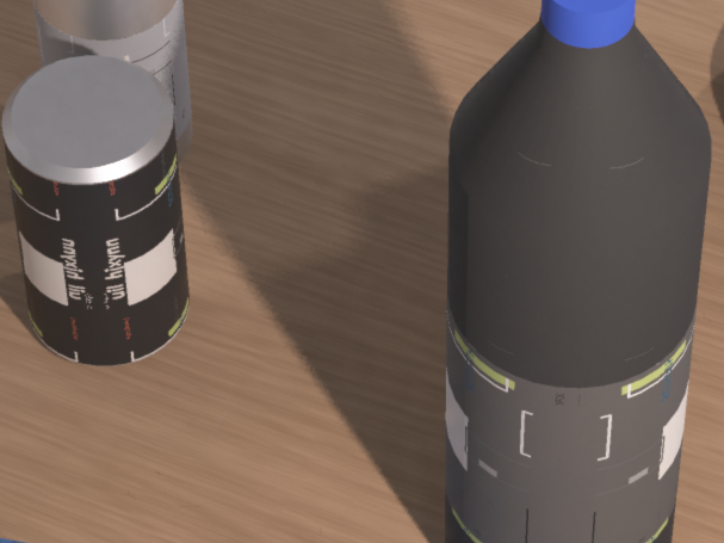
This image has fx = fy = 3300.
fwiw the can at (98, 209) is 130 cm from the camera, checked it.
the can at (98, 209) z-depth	130 cm.
